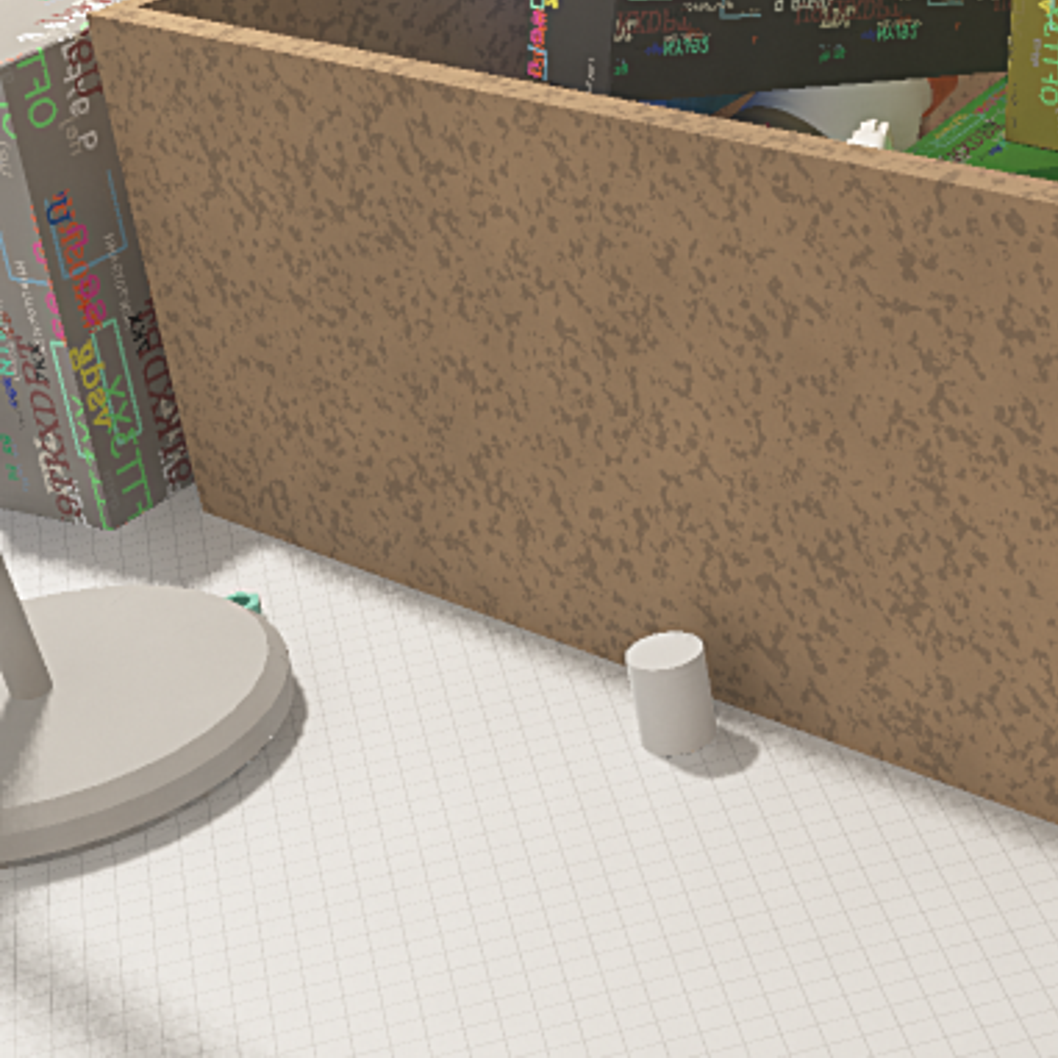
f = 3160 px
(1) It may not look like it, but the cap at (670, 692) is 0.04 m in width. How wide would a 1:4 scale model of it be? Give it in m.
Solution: It works out to 0.01 m.
